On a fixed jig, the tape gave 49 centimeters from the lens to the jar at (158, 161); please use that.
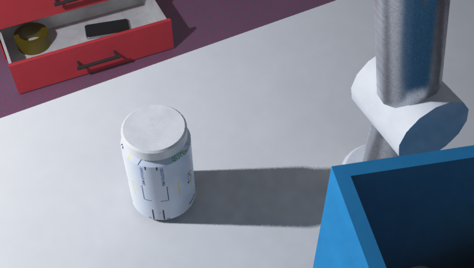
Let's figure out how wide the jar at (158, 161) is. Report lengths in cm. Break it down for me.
Distance from the camera = 49.0 cm (from the question)
Endpoints: (124, 165), (192, 159)
Apparent size = sqrt((192 - 124)^2 + (165 - 159)^2) = 68 px
Focal length ≈ 620 px
True size = distance from the camera * apparent size / focal length = 49.0 * 68 / 620 = 5.4 cm
